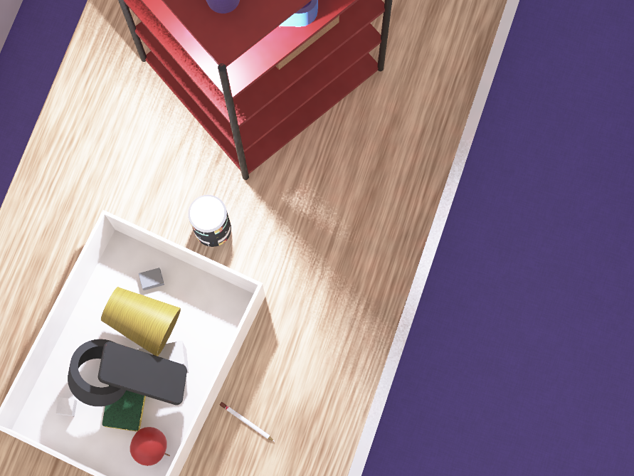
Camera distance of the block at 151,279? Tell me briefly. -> The camera depth at the block at 151,279 is 2.31 meters.
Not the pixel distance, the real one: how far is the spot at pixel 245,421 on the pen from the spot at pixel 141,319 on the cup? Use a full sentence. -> In the real scene, the spot at pixel 245,421 on the pen and the spot at pixel 141,319 on the cup are separated by 0.26 meters, point to point.
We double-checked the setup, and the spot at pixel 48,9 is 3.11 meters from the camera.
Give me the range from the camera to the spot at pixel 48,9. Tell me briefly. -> The depth of the spot at pixel 48,9 is 3.11 meters.
